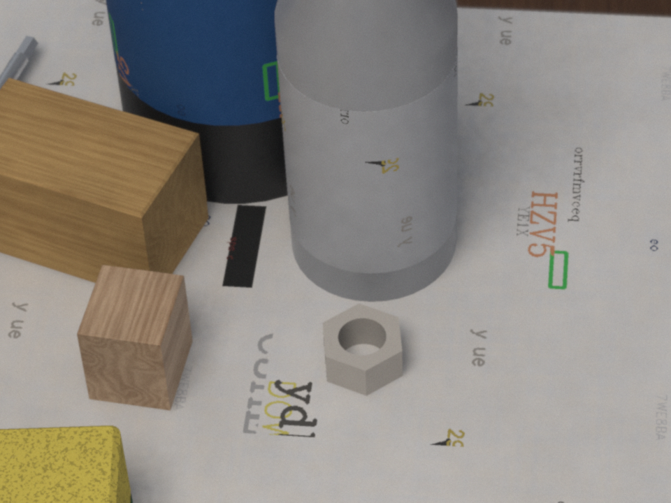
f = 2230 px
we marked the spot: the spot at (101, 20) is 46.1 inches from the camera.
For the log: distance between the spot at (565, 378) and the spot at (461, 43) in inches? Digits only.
8.9

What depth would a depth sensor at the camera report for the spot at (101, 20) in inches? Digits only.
46.1

